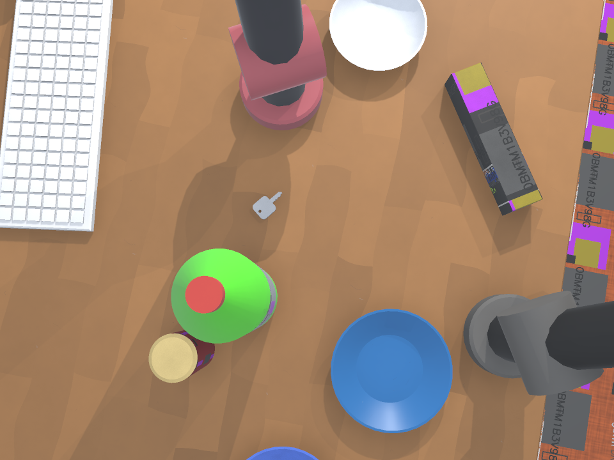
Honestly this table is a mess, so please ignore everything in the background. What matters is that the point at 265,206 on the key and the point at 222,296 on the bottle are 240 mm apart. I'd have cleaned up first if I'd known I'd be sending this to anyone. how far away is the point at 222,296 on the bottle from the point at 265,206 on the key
240 mm
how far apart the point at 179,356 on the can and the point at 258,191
Roughly 186 mm
